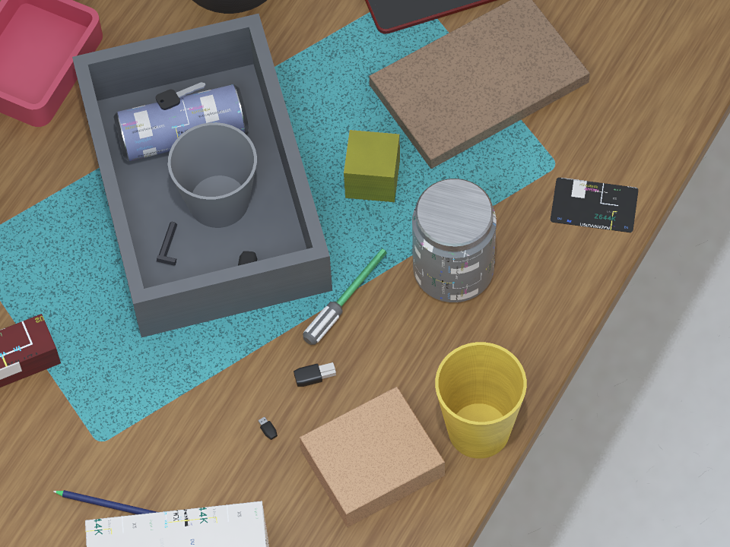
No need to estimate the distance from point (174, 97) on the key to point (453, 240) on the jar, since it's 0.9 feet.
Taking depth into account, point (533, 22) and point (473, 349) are 1.1 feet apart.
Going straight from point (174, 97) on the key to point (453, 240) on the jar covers 0.9 feet.
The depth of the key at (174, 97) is 6.4 feet.
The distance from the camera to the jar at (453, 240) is 6 feet.
